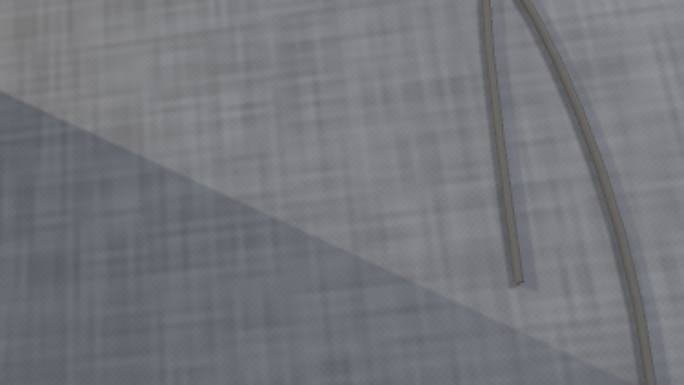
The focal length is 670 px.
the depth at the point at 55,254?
234 mm

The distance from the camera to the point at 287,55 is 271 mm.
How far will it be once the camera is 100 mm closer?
171 mm

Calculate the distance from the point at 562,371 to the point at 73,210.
191 mm

